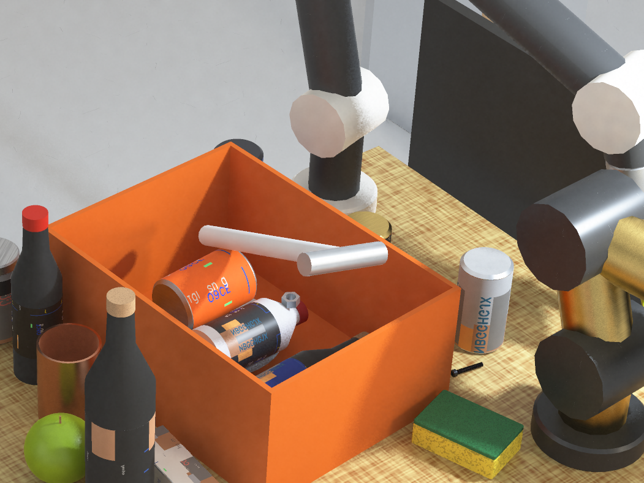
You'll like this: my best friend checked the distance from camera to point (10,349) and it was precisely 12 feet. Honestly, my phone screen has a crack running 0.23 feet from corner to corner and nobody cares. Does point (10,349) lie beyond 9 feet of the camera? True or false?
True.
